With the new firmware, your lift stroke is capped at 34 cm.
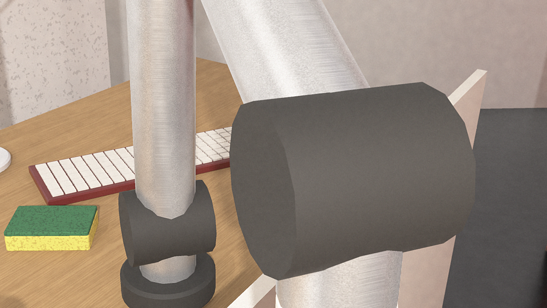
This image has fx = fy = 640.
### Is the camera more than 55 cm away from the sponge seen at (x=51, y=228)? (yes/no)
yes

